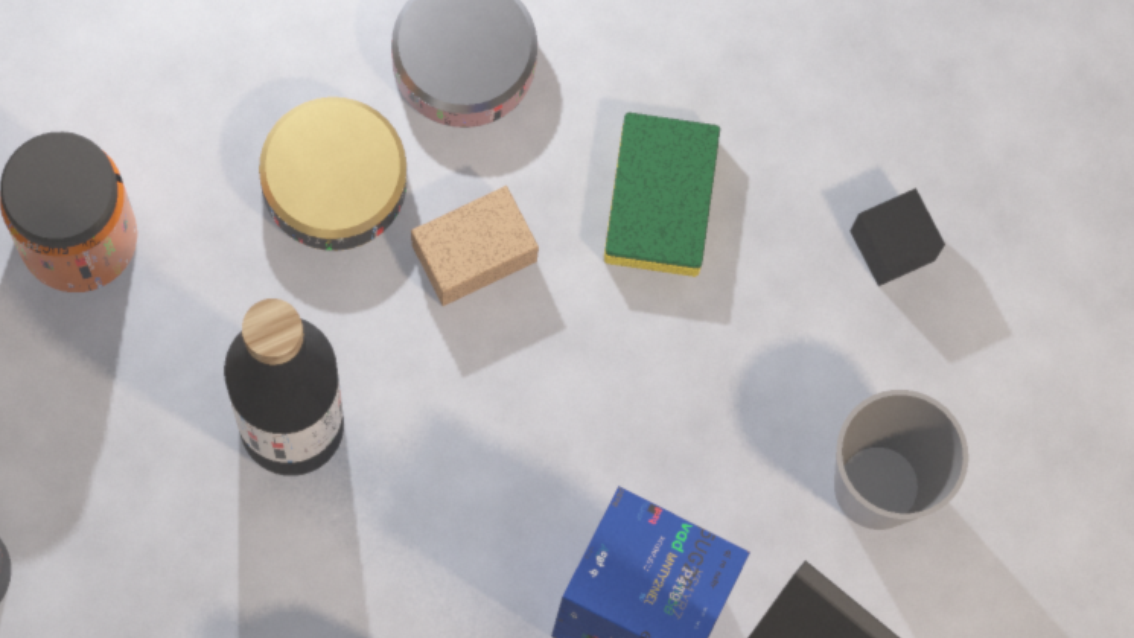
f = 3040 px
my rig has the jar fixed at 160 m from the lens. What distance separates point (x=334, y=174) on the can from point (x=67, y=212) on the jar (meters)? ~0.17 m
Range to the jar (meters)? About 1.66 m, going by the photo. Is 160 m a typo?
